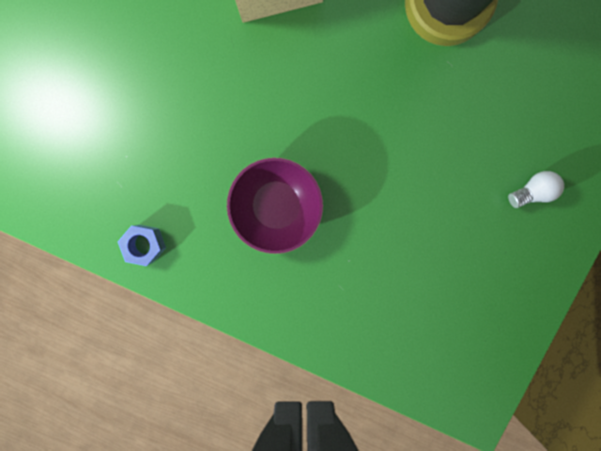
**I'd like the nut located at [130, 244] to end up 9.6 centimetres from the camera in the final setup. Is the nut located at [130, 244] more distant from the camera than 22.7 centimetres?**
yes

